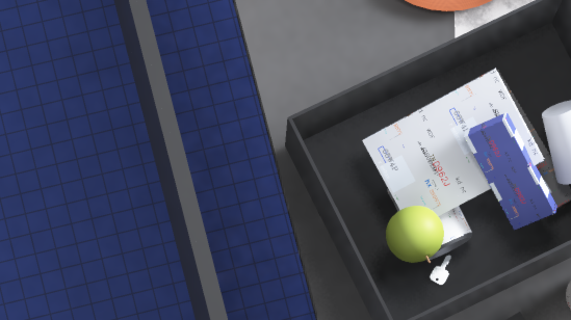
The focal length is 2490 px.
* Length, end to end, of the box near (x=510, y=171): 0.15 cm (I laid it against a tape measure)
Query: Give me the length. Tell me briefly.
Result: 0.15 cm can't be right. It looks like about 0.15 metres.
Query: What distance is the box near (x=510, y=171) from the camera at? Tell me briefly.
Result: The box near (x=510, y=171) sits about 3.17 metres away.
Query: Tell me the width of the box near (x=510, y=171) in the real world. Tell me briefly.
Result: I'd estimate 0.06 metres.
